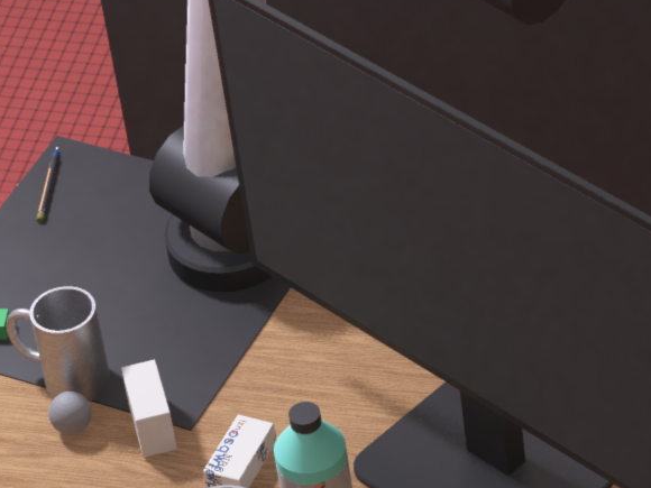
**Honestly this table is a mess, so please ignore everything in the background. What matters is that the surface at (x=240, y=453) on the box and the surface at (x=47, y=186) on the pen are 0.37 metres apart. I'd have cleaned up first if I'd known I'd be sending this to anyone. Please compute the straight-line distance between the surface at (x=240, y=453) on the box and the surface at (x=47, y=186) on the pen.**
0.37 metres.

